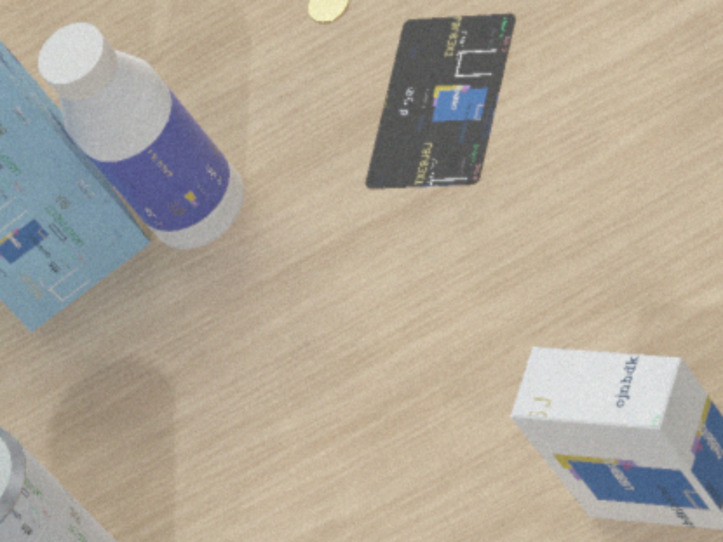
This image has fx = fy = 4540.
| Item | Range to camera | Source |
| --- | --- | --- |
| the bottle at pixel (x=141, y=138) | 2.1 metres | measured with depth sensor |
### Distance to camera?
2.1 metres from the camera.

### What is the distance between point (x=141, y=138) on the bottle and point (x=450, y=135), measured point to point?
It comes to 0.15 metres.

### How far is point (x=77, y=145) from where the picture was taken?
Depth: 2.18 metres.

